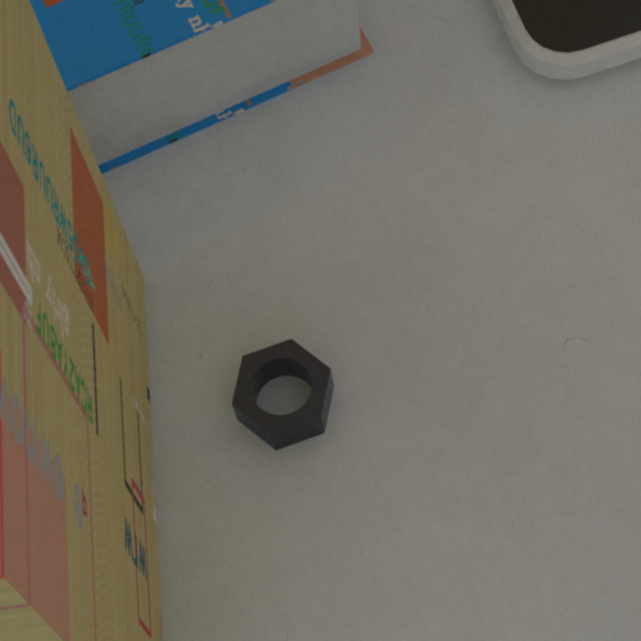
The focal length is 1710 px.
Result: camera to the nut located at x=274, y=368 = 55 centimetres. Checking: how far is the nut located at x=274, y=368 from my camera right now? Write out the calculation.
Depth = 55.0 cm (as stated)
There's nothing to calculate: the depth is 55.0 cm.
